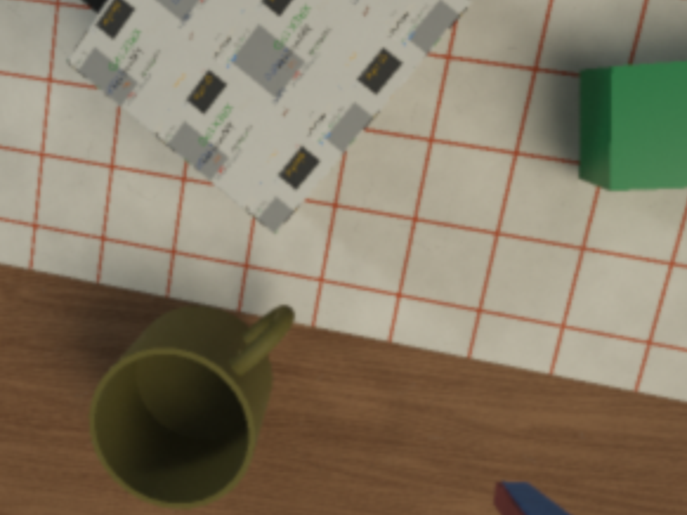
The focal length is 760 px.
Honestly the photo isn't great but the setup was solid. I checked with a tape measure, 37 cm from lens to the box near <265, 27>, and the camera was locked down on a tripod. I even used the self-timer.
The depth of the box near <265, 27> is 37 cm.
